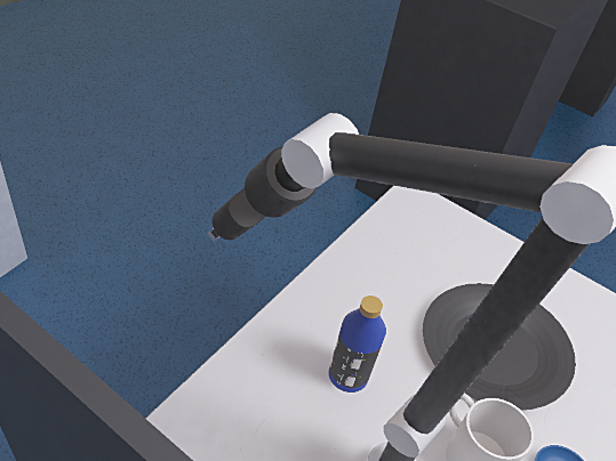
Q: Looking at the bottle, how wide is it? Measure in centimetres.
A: Roughly 6.1cm.
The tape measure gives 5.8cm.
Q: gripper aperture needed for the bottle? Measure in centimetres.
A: 5.8cm.
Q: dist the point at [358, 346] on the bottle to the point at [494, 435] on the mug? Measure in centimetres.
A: Roughly 24.2cm.
